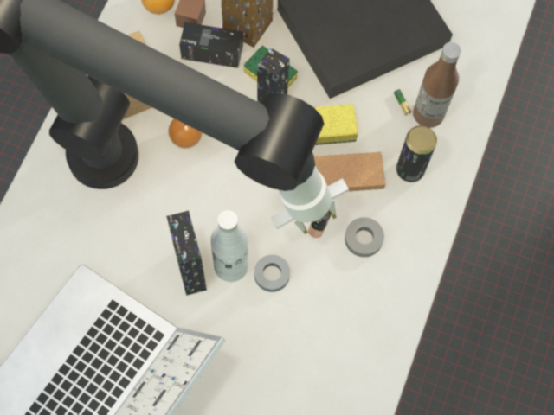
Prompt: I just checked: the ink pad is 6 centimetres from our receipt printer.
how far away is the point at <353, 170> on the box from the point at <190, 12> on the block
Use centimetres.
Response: 43 centimeters

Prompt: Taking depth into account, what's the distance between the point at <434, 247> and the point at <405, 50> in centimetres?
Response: 38 centimeters

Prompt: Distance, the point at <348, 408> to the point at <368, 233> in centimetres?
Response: 31 centimeters

